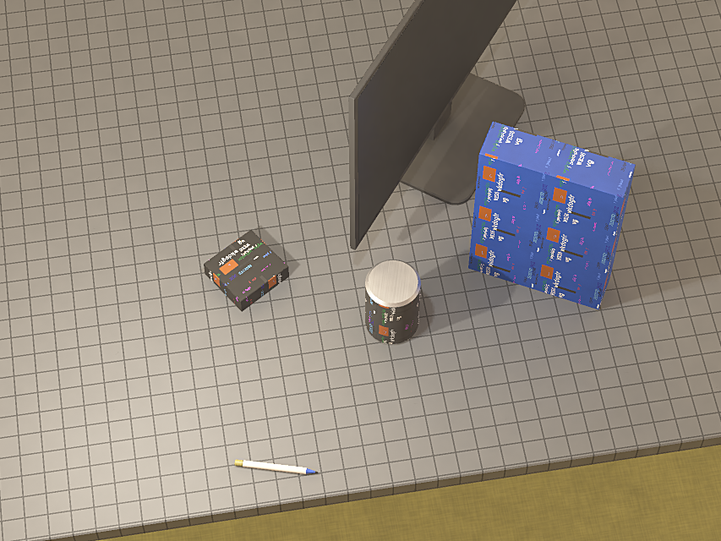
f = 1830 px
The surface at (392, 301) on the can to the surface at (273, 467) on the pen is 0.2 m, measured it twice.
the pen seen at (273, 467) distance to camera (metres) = 1.8
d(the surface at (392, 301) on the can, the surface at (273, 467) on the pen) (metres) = 0.2
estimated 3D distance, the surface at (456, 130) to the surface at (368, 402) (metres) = 0.3
